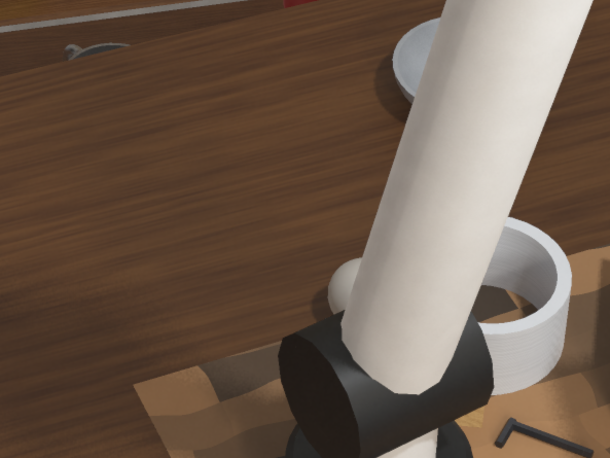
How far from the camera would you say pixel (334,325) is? Close to 56.6 in.
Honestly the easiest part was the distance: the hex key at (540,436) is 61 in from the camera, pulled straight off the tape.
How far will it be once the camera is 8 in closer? Going by the figure you gave, it's 53 in.
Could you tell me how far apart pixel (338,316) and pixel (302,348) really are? I get 1 in.
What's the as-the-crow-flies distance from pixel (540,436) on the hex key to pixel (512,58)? I get 15.8 in.
